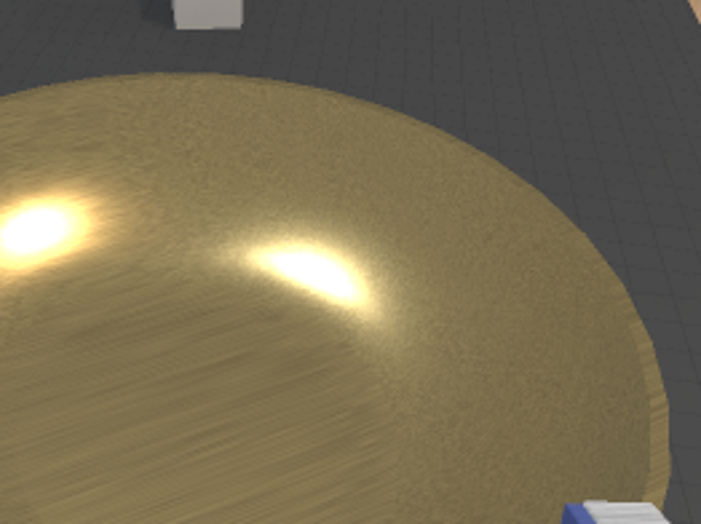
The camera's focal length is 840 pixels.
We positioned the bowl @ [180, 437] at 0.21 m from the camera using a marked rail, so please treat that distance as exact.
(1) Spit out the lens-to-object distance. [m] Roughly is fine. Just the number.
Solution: 0.21
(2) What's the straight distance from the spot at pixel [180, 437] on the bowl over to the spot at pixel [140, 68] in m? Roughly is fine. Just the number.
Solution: 0.2
